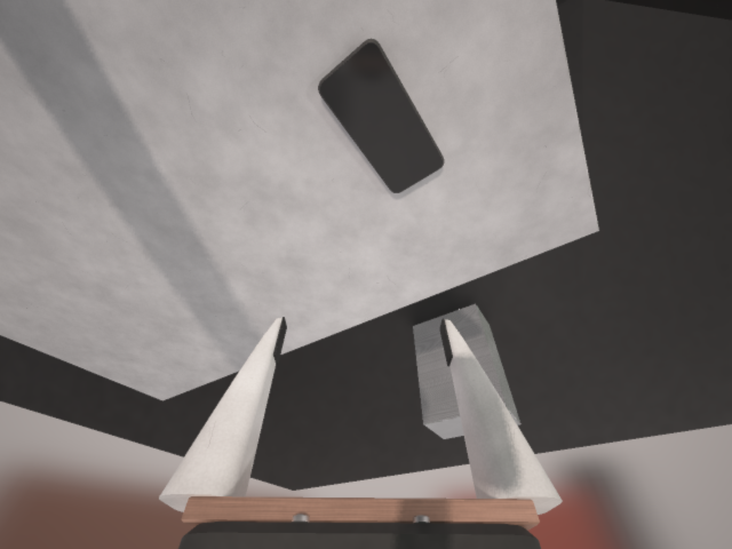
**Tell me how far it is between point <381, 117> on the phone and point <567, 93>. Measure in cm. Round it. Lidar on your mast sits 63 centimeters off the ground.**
18

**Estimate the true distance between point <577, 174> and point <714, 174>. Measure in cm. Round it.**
155

